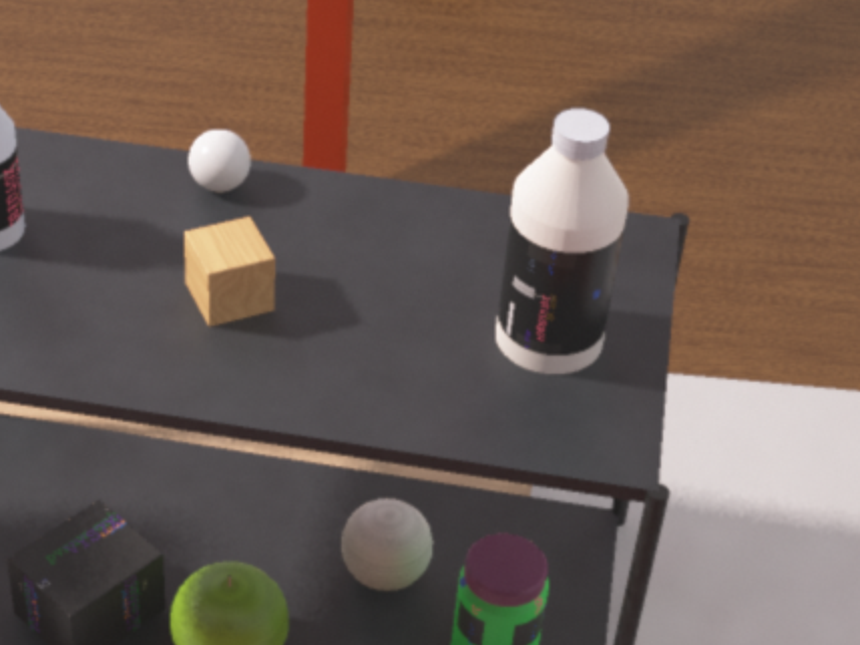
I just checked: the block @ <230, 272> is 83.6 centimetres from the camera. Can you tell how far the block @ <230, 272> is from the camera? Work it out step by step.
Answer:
Depth ≈ 83.6 cm (your figure)
There's nothing to calculate: the depth is 83.6 cm.
